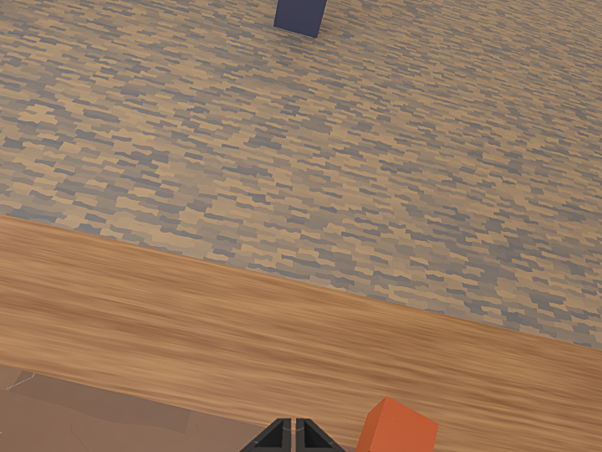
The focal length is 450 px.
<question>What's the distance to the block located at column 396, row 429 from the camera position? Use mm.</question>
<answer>241 millimeters or so.</answer>
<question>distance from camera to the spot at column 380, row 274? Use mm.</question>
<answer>Approximately 1270 millimeters.</answer>
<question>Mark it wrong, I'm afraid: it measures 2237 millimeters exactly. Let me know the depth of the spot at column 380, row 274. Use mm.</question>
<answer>The depth is 2237 millimeters.</answer>
